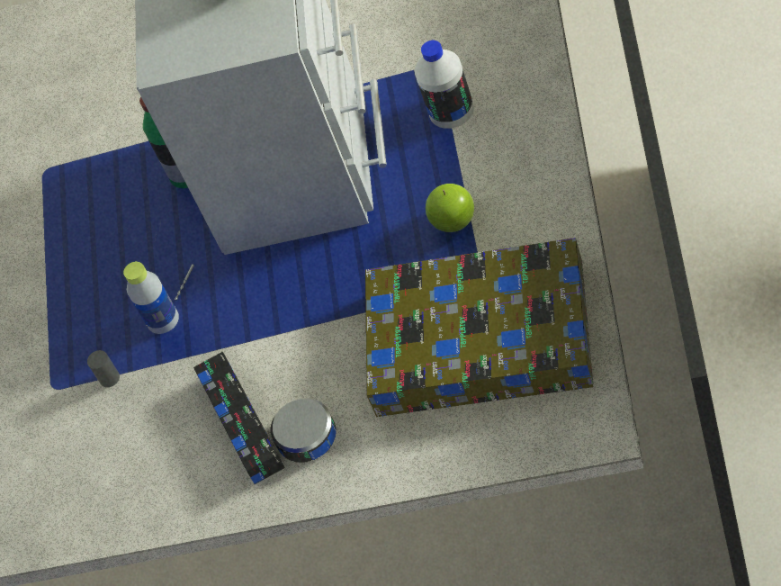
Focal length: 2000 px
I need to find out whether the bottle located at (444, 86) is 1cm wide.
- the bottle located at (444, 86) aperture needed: 7cm.
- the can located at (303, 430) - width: 8cm.
